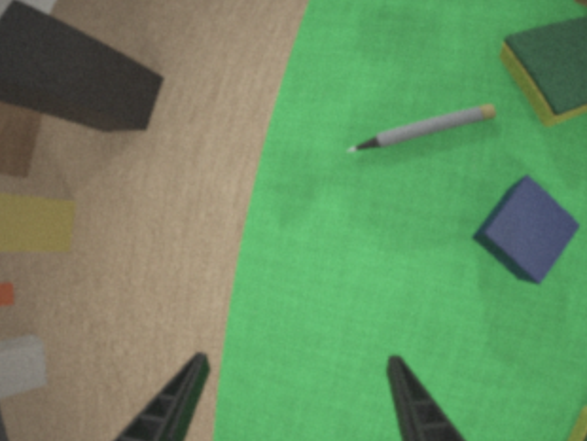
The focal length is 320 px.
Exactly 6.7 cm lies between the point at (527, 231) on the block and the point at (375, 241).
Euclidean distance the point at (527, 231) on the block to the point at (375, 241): 6.7 cm
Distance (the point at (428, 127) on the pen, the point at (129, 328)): 113.9 cm
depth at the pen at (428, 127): 13 cm
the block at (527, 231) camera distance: 9.1 cm
